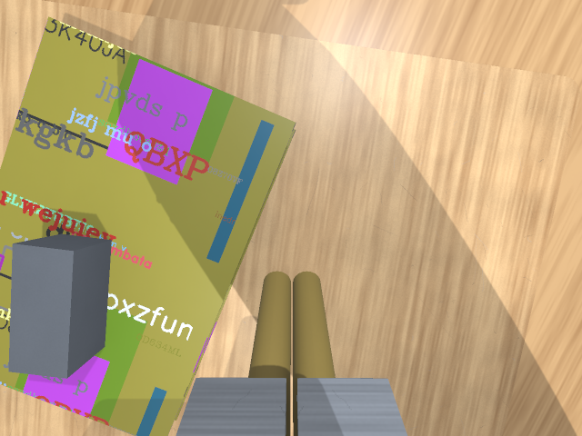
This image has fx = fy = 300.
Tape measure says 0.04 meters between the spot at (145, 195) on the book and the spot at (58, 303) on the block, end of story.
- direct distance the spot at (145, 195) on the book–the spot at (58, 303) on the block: 0.04 meters.
